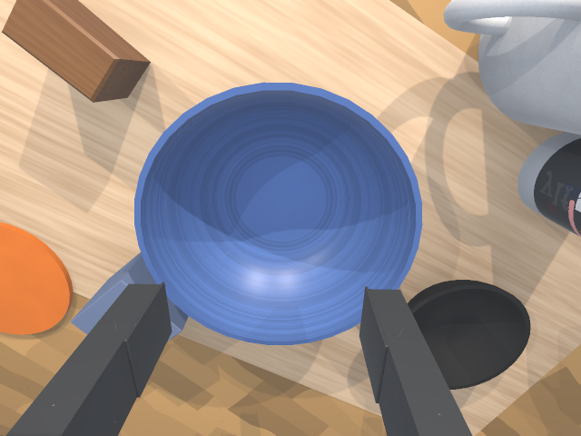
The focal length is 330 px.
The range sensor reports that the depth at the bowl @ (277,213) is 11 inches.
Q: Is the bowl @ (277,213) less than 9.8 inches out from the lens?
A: No
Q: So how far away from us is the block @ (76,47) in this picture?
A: The z-distance from the camera to the block @ (76,47) is 7.5 inches.
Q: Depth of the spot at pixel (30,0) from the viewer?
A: The camera sees the spot at pixel (30,0) at a depth of 7.1 inches.
